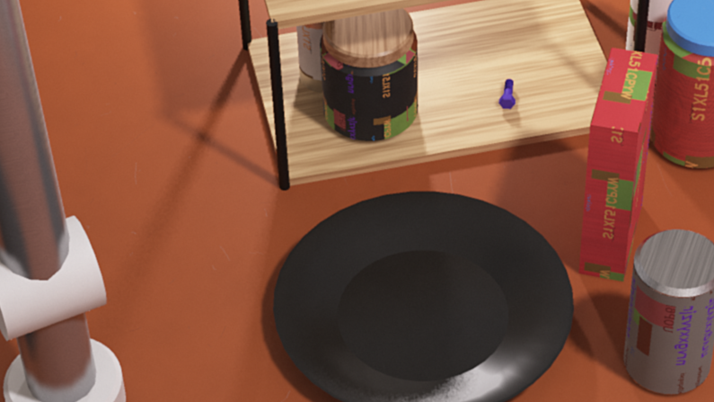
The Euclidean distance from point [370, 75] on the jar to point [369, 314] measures 0.2 m.
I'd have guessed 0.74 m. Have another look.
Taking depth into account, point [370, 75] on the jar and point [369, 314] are 0.2 m apart.
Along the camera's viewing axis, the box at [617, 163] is 1.54 m out.
